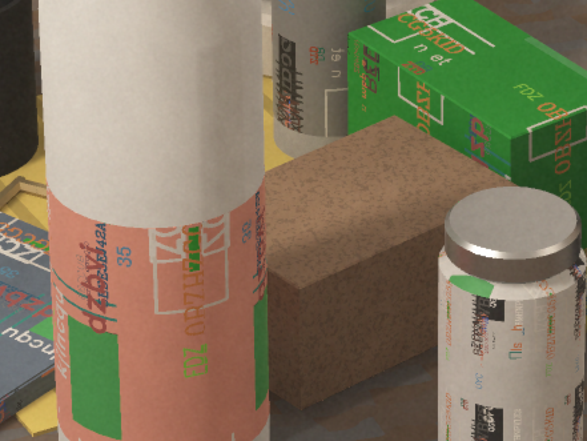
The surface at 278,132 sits 7.2 ft from the camera.
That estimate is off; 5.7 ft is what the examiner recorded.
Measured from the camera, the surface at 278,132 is 5.7 ft away.
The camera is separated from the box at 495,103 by 5.4 ft.
